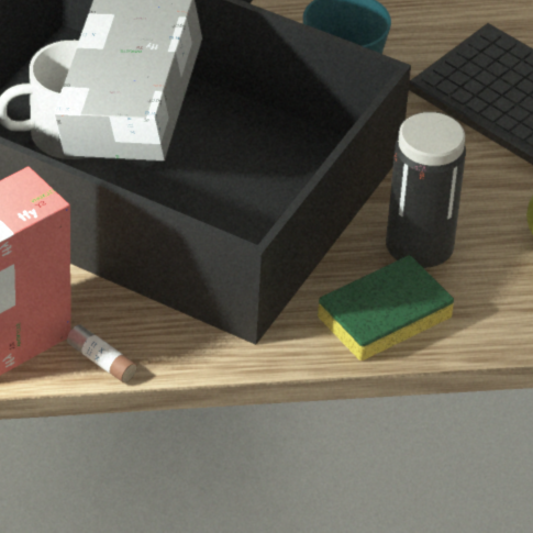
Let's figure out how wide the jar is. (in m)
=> Around 0.06 metres
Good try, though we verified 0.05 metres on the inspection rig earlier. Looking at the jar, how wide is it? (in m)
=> 0.05 metres
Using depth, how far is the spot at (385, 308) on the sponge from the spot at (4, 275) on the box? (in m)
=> Around 0.29 metres
